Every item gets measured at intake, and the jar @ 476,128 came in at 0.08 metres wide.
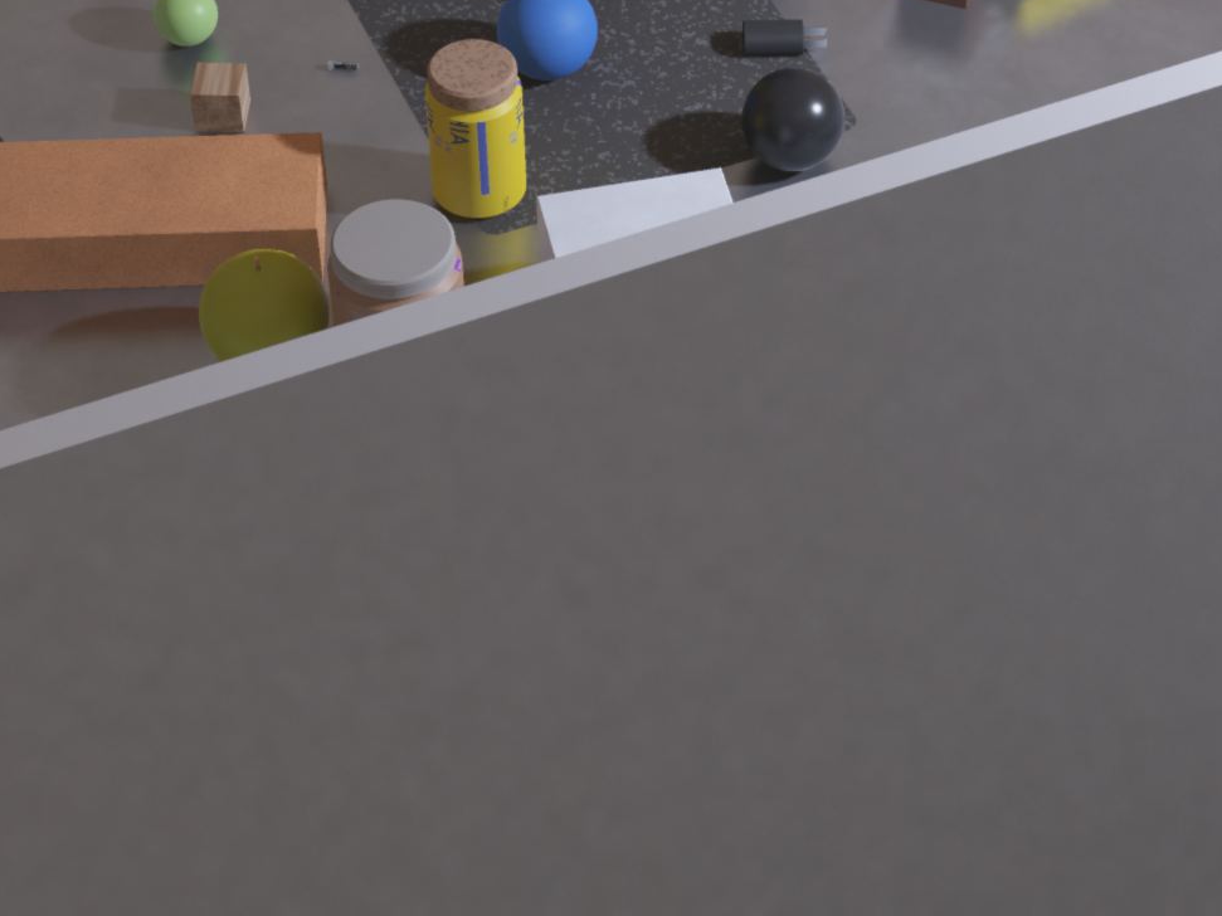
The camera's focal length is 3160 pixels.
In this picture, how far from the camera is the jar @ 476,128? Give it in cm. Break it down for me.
Physical span = 8.0 cm (from the question)
Edge pixels: (428, 130), (522, 126)
Apparent span = √((522 − 428)² + (130 − 126)²) = 94 px
Distance = focal length × physical span / apparent span = 3160 × 8.0 / 94 = 268.9 cm
